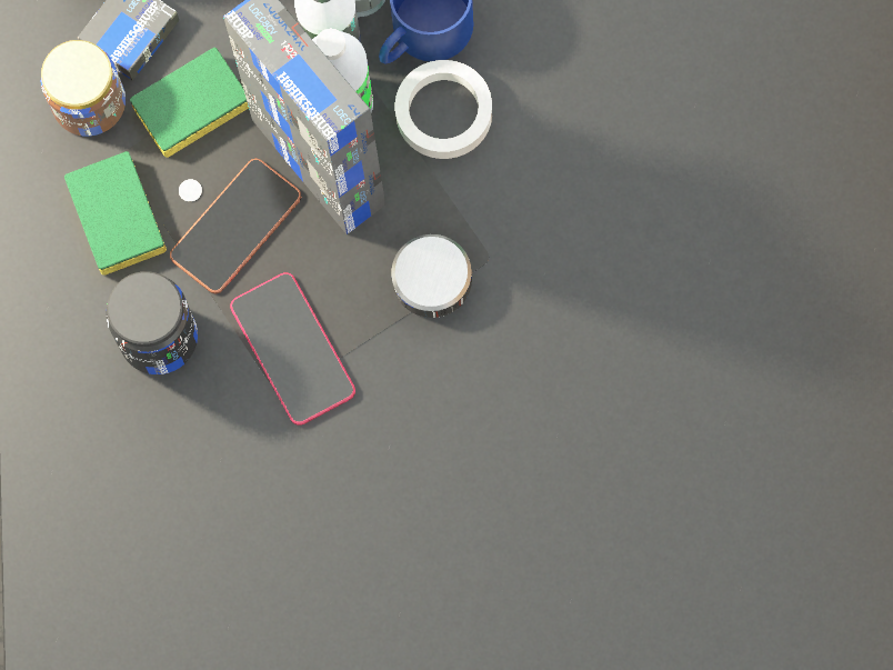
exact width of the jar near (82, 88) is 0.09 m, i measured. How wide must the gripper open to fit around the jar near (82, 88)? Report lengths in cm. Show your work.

Real size ≈ 9.0 cm (as stated)
There's nothing to calculate: the width is 9.0 cm.
